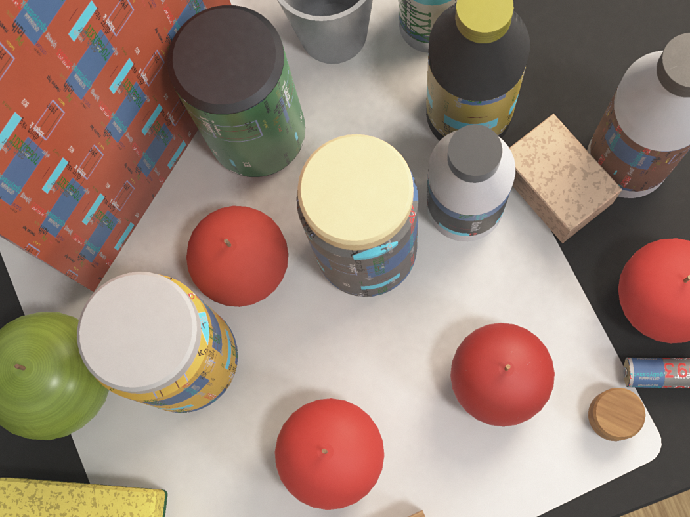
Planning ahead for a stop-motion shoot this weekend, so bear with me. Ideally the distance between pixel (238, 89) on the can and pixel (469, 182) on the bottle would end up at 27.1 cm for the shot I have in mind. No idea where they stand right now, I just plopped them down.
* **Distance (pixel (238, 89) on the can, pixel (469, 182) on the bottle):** 13.8 cm
